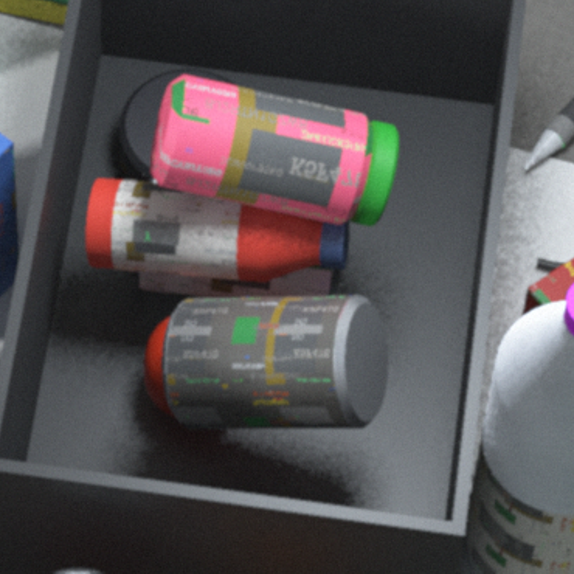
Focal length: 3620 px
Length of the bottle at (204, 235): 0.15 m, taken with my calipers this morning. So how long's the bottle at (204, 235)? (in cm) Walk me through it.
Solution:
True size = 15.0 cm (from the question)
No estimate is needed, so the answer is 15.0 cm.
